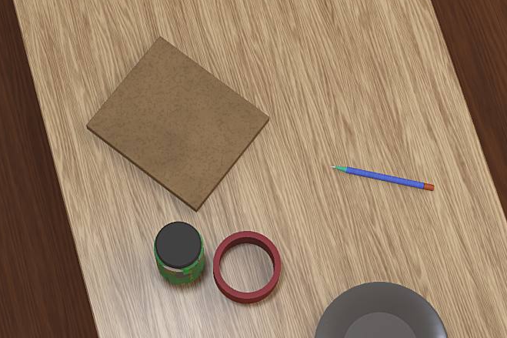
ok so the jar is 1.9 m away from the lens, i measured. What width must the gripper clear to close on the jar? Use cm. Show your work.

Distance from the camera = 190.0 cm (given)
Endpoints: (155, 253), (203, 253)
Size in the image = 203 - 155 = 48 px
Focal length ~ 1490 px
Physical size = distance from the camera * size in the image / focal length = 190.0 * 48 / 1490 = 6.1 cm
